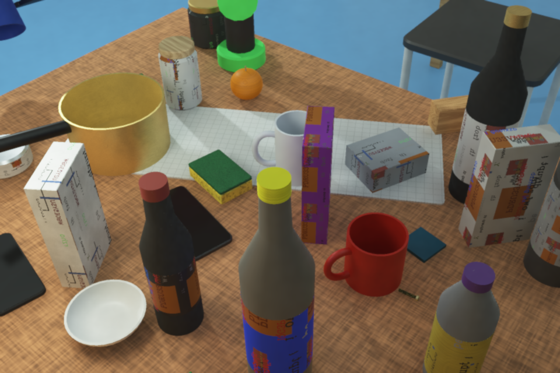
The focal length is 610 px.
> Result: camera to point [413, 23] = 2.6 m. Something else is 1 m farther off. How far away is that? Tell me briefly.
It works out to 3.6 m.
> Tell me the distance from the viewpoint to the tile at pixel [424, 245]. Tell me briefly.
The tile at pixel [424, 245] sits 0.758 m from the camera.
